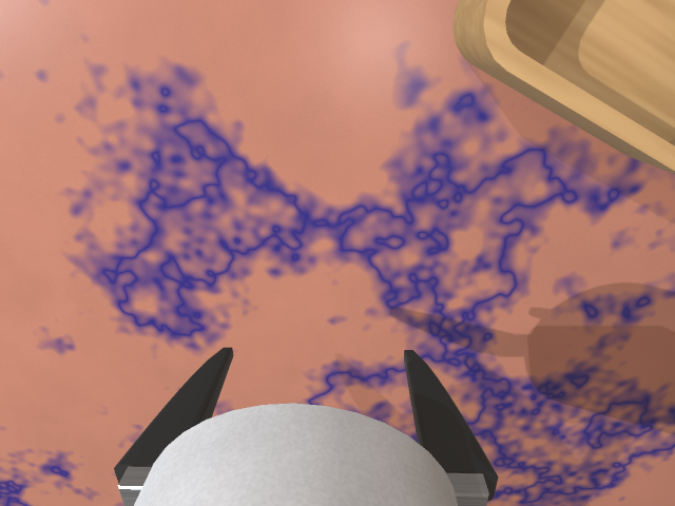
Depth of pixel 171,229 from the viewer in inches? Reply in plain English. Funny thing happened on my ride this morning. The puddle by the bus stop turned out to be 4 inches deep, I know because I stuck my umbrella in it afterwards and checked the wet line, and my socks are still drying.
Approximately 7.6 inches.

